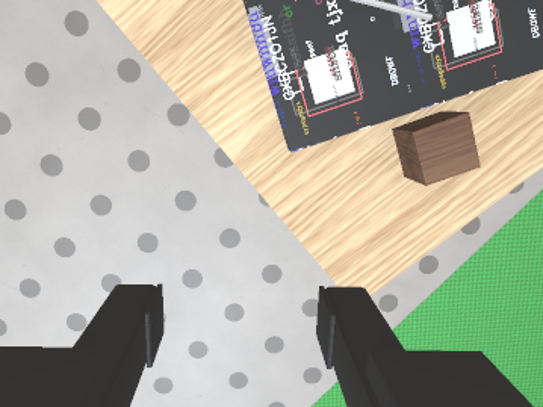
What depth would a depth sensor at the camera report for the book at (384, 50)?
10.5 in
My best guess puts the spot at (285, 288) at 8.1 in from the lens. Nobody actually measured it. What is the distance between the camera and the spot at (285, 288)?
12.5 in
